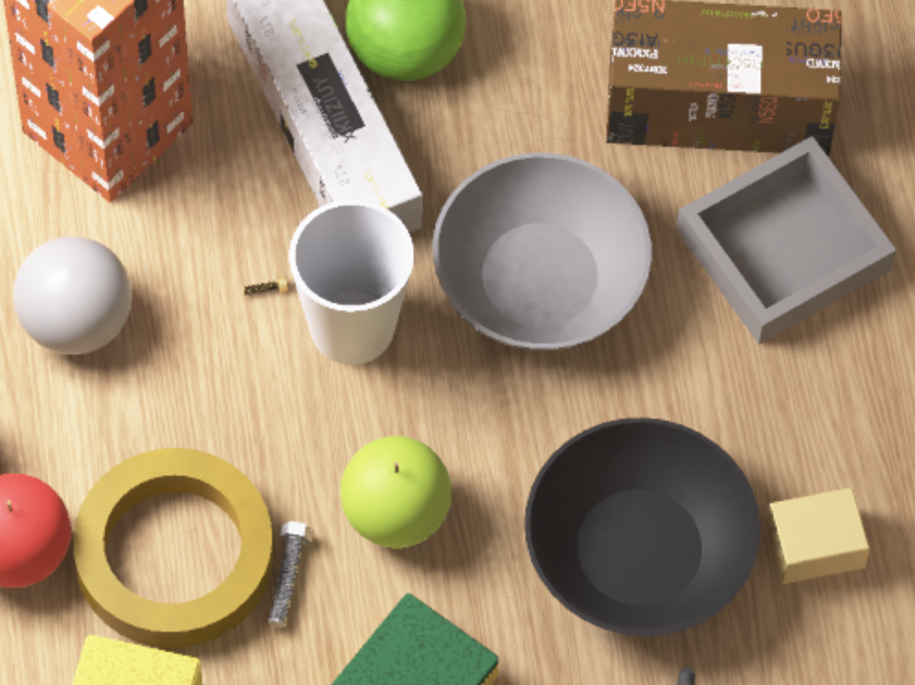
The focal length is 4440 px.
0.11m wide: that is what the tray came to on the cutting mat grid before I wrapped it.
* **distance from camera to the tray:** 2.88m
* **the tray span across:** 0.11m
